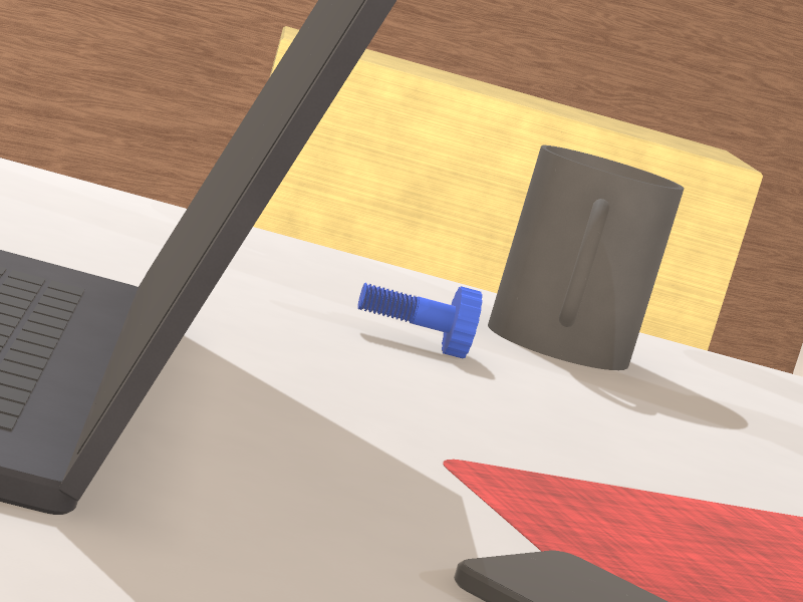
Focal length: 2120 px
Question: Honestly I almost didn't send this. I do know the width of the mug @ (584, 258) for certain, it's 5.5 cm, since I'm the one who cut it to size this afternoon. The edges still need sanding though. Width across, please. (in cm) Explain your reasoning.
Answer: Real span ≈ 5.5 cm (from the question)
No estimate is needed, so the answer is 5.5 cm.
